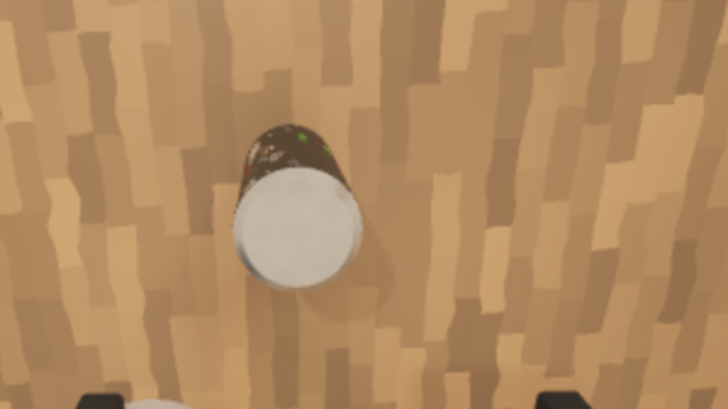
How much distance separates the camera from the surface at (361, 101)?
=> 38.2 cm.
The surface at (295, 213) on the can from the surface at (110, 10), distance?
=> 18.3 cm.
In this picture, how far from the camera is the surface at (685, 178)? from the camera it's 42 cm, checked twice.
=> 42 cm.
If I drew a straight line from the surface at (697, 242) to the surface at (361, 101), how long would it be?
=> 22.9 cm.
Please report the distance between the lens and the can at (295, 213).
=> 25.3 cm.
